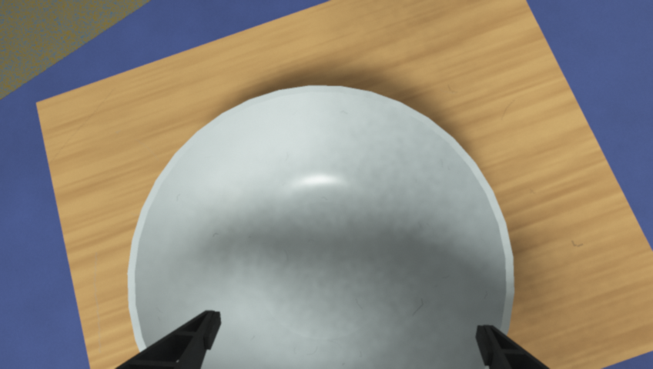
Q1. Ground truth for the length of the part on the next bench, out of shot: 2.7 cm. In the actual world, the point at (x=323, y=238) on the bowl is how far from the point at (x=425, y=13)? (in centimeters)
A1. around 13.6 centimeters

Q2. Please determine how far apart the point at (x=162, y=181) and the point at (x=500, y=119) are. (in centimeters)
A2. around 16.9 centimeters

